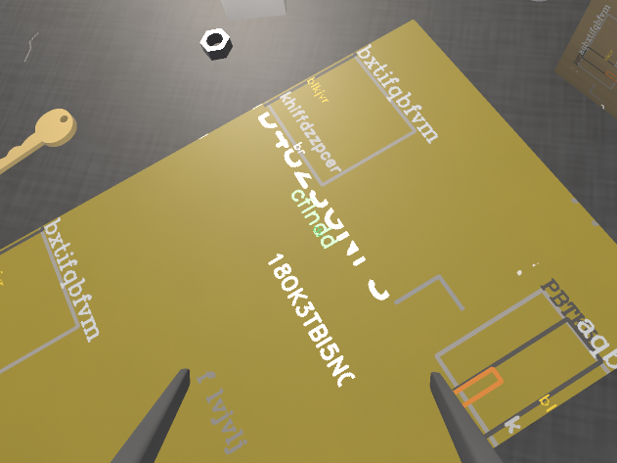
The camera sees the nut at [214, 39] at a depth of 246 millimetres.
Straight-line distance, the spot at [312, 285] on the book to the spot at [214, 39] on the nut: 139 millimetres.
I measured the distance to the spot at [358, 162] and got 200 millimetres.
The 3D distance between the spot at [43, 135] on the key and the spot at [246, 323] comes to 141 millimetres.
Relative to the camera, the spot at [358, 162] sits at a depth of 200 millimetres.
